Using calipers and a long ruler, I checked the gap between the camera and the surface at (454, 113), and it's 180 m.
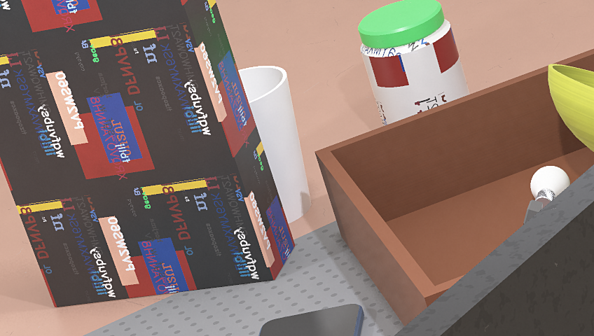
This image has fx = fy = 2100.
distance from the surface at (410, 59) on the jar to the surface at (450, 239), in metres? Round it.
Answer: Just about 0.2 m.
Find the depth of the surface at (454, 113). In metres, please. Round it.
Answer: I think there's been a mix-up: it looks like 1.6 m, not 180 m.
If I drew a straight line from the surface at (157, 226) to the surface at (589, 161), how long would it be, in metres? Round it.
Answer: It comes to 0.3 m.
